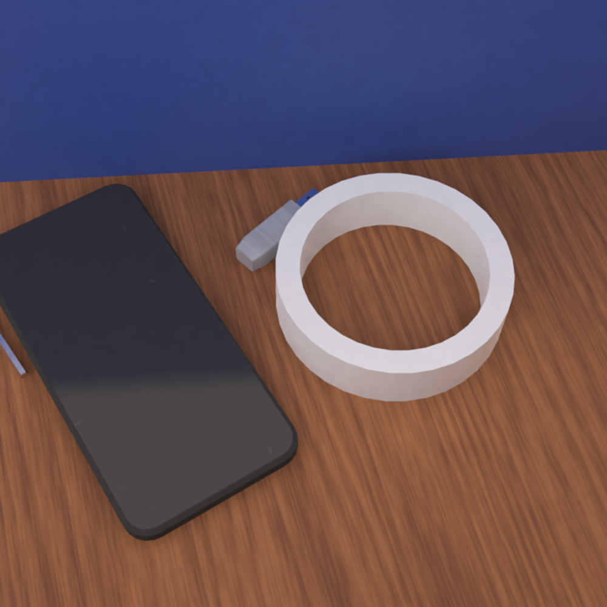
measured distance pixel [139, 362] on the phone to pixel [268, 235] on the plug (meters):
0.08
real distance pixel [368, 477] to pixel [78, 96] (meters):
0.19
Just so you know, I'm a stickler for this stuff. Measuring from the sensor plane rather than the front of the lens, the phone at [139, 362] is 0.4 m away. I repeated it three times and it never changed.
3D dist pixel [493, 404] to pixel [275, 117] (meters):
0.15
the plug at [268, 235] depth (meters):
0.43
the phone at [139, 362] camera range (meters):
0.4
